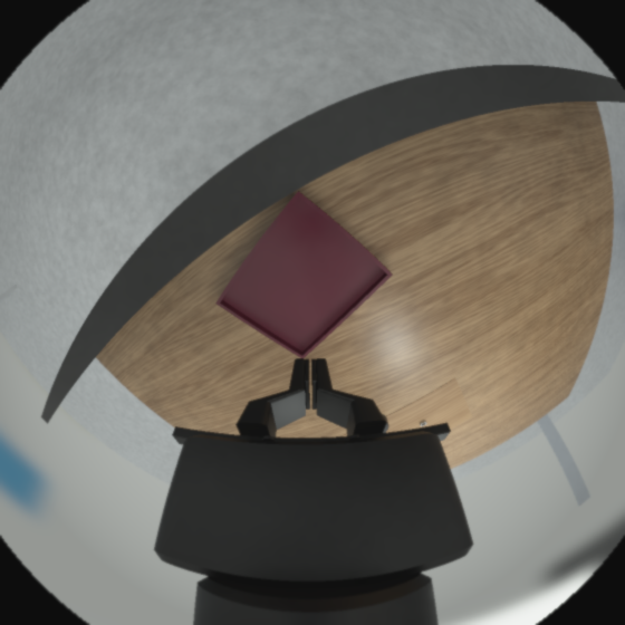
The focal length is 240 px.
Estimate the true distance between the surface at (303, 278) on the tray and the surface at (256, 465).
25.5 cm or so.
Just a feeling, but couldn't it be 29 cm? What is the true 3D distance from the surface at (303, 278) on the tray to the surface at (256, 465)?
About 25.5 cm.
